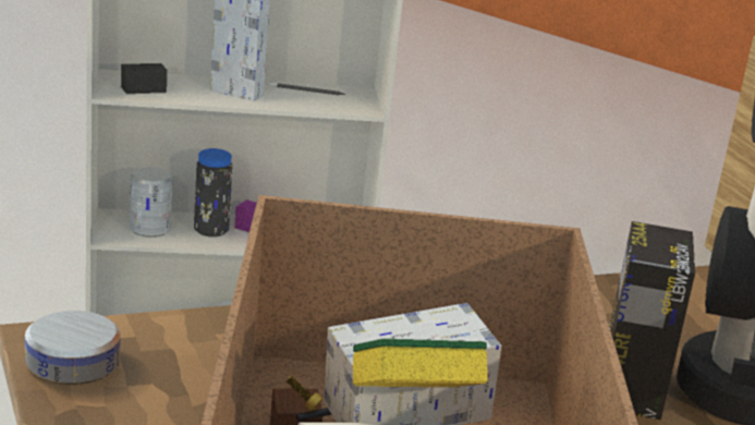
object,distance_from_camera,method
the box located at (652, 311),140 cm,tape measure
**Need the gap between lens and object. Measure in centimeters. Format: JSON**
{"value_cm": 140}

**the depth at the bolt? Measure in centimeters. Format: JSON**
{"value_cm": 128}

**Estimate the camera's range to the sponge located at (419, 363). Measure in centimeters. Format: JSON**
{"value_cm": 111.5}

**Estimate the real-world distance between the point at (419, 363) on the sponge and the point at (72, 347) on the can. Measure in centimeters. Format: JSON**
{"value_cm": 44.2}

